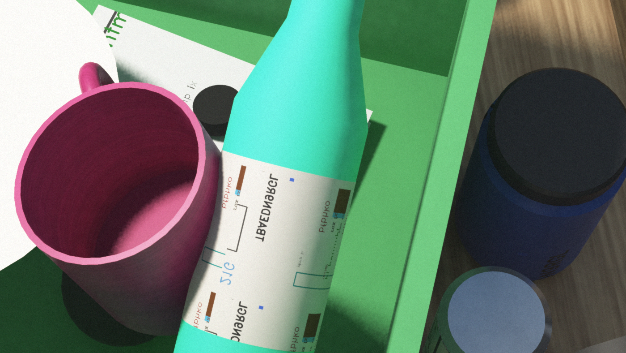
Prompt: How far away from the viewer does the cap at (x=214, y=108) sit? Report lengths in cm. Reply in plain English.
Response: Seen from the camera, the cap at (x=214, y=108) lies at a depth of 75.3 cm.

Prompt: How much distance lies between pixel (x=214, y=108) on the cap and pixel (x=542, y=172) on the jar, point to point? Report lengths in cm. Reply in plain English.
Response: The segment joining pixel (x=214, y=108) on the cap and pixel (x=542, y=172) on the jar has a length of 20.5 cm.

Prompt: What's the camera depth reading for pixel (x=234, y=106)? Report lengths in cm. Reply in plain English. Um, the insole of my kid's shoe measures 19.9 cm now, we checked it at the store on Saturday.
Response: Along the camera's viewing axis, pixel (x=234, y=106) is 56.6 cm out.

